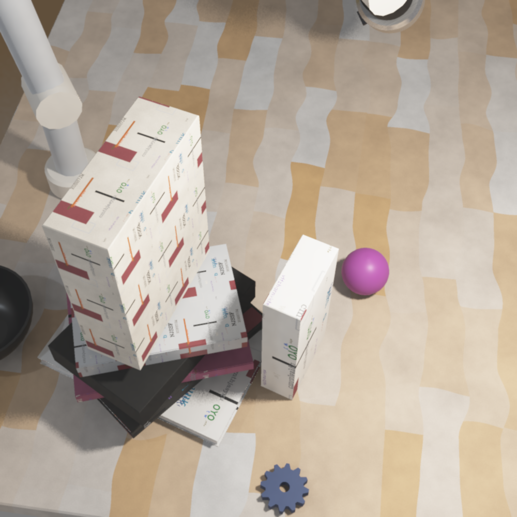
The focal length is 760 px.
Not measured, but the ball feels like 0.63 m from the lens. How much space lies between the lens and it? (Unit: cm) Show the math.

Real span ~ 5.5 cm
Edges: (348, 254), (381, 288)
Apparent span = sqrt((381 - 348)**2 + (288 - 254)**2) = 47 px
Distance from the camera = focal length * real span / apparent span = 760 * 5.5 / 47 = 88.9 cm
